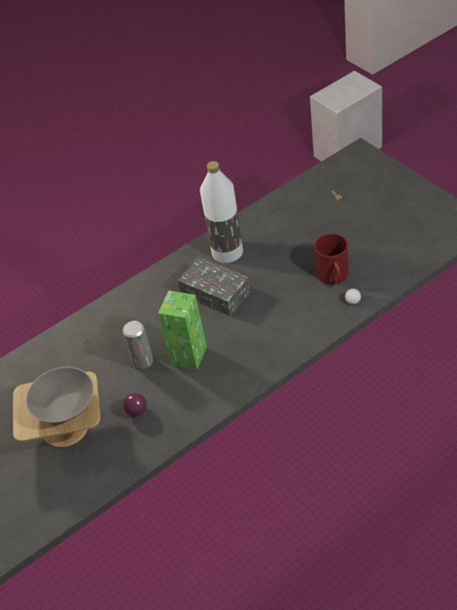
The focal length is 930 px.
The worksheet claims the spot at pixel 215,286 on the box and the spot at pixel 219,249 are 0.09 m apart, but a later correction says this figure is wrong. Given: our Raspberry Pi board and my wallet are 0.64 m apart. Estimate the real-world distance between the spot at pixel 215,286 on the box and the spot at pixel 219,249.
It's about 0.15 m.
